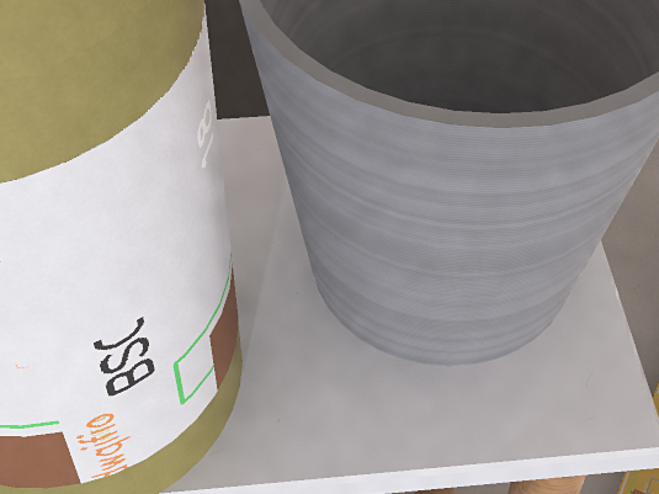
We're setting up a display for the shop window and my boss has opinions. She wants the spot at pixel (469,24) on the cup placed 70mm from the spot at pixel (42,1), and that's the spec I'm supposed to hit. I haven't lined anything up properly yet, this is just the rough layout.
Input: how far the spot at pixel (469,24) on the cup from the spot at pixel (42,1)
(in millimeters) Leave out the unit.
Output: 129
